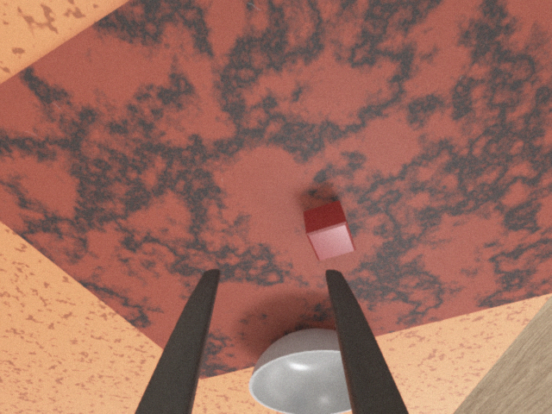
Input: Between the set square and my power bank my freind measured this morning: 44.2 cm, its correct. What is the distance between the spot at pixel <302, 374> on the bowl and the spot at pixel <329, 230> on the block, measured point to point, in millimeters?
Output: 232 mm
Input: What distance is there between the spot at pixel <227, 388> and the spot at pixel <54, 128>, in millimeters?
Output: 360 mm
